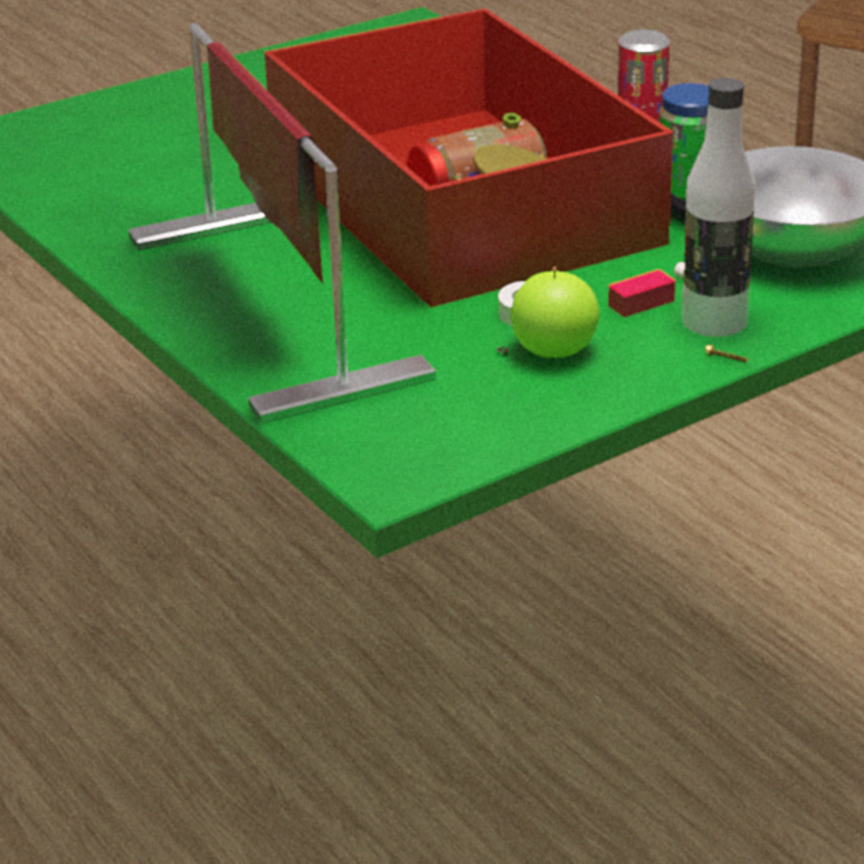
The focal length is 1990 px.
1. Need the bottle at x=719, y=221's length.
Approximately 0.24 metres.
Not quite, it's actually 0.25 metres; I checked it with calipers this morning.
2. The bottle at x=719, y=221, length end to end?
0.25 metres.
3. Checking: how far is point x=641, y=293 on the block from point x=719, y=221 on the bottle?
Approximately 0.13 metres.
